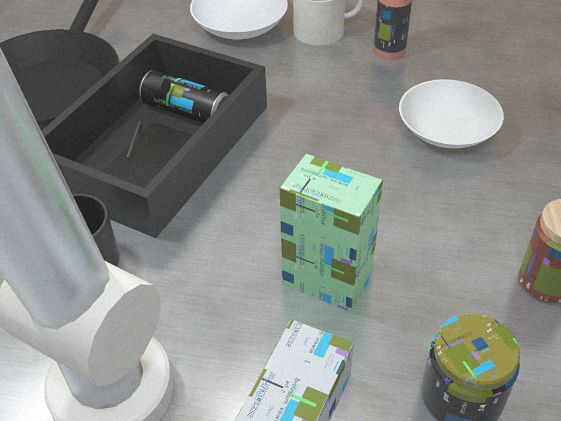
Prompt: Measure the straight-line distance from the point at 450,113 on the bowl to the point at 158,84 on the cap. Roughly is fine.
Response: 0.44 metres

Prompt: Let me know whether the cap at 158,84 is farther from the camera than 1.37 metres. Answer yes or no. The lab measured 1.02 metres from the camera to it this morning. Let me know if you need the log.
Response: No

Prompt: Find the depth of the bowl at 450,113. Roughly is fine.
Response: 1.06 metres

